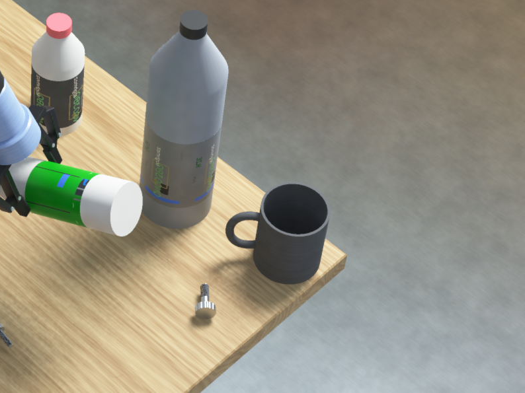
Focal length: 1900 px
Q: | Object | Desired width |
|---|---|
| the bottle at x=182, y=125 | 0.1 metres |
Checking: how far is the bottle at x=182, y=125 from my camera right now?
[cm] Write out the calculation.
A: Real size ≈ 8.6 cm
Edges: (145, 115), (221, 123)
Size in the image = √((221 − 145)² + (123 − 115)²) = 76 px
Distance = focal length × real size / size in the image = 1900 × 8.6 / 76 = 215.0 cm
